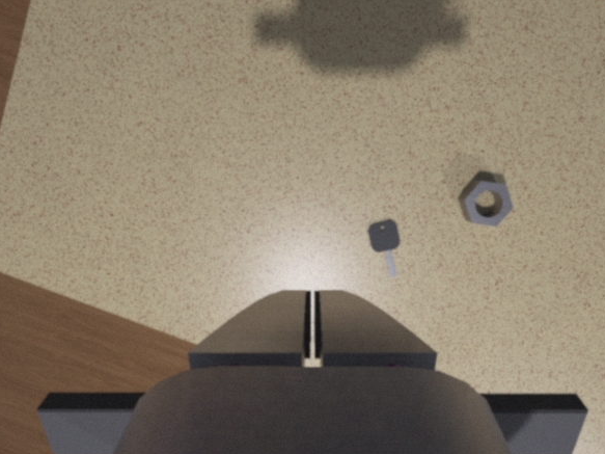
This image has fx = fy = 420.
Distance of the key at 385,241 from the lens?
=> 0.403 meters
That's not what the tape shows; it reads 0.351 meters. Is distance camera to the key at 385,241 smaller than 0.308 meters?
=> No
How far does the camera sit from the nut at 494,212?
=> 0.335 meters
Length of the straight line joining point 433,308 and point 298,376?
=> 0.313 meters
